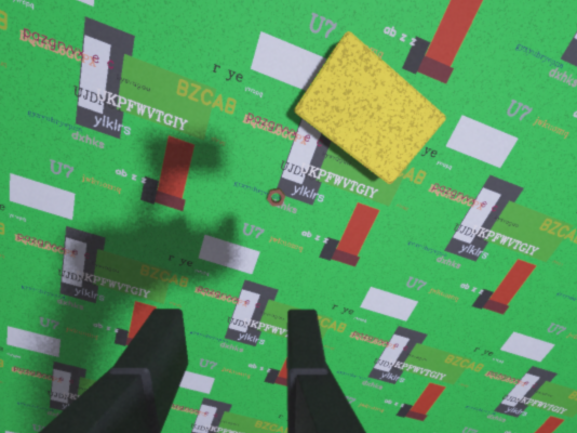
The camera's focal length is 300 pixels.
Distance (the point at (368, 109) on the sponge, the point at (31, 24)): 28.9cm
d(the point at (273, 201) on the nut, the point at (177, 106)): 12.4cm
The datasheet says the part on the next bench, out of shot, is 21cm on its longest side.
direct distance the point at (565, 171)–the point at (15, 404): 72.3cm
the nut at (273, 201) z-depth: 30.3cm
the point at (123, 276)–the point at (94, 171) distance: 11.8cm
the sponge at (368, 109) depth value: 24.9cm
